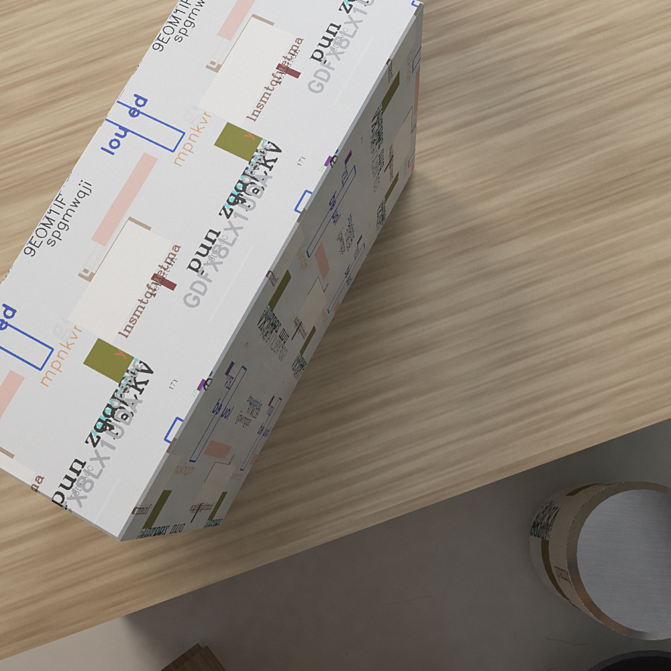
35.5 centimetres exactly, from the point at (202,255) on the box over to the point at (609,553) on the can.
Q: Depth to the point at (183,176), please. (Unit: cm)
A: 24.7 centimetres
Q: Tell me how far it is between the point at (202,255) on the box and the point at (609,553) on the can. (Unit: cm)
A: 35.5 centimetres
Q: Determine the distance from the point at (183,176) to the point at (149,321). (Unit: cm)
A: 5.1 centimetres
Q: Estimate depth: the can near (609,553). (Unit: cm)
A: 46.6 centimetres
